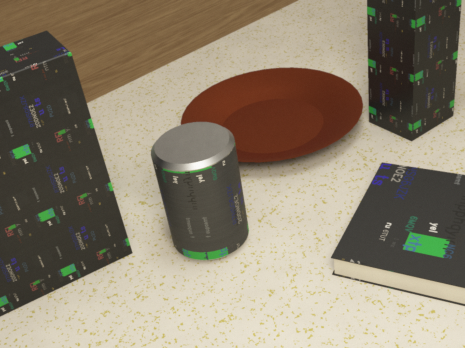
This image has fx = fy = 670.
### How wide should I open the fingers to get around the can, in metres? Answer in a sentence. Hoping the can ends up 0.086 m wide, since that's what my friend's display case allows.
Width-wise, the can comes in at 0.071 m.

